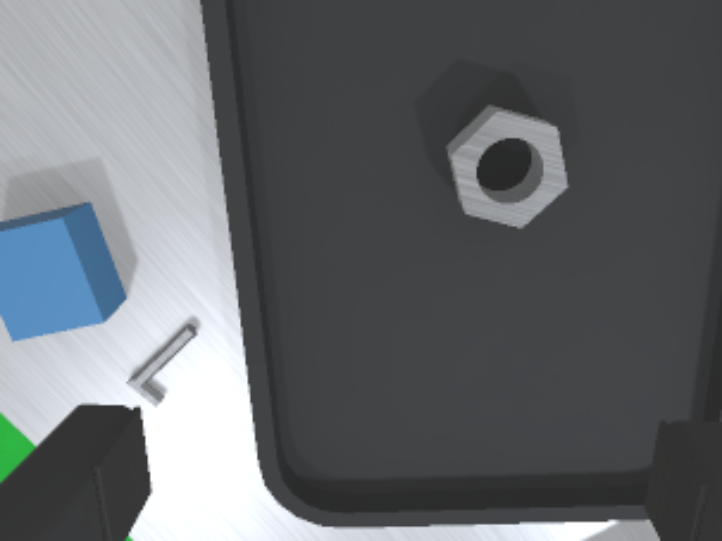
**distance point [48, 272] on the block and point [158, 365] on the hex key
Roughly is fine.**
0.05 m

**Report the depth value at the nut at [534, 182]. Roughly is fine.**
0.2 m

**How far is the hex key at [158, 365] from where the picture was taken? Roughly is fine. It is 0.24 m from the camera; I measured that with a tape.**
0.24 m

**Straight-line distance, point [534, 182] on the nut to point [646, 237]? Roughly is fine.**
0.05 m

